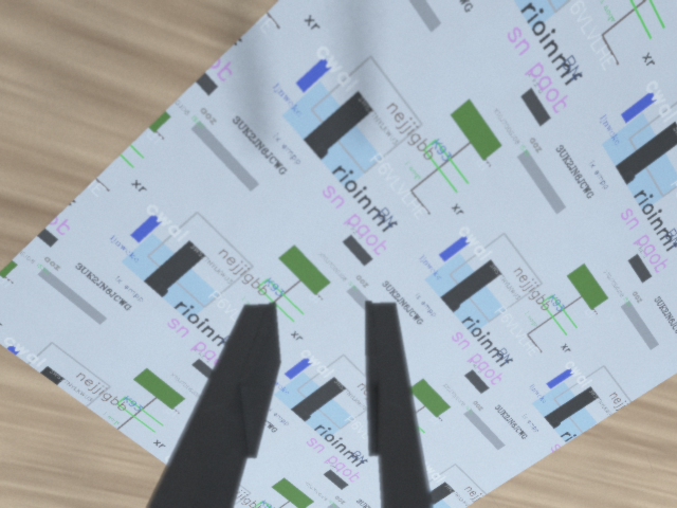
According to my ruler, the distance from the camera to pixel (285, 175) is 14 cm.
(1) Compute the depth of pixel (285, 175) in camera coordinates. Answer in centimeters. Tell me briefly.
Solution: It's 14 cm.
